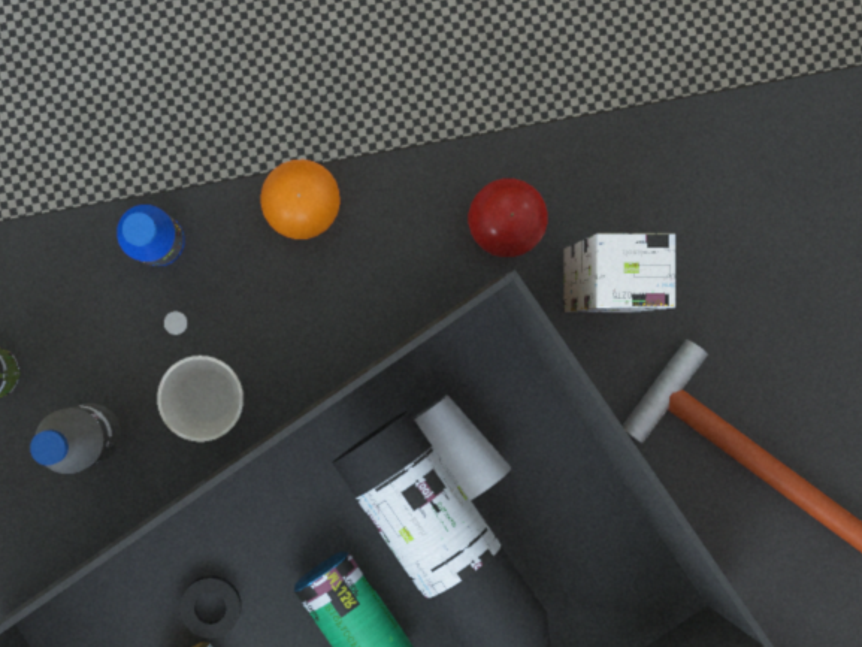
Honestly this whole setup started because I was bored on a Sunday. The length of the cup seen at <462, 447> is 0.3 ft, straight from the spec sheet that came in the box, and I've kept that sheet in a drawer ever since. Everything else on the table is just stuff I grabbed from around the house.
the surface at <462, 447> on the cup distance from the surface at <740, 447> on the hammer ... 0.9 ft
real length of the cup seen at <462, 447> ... 0.3 ft
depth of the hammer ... 4.9 ft
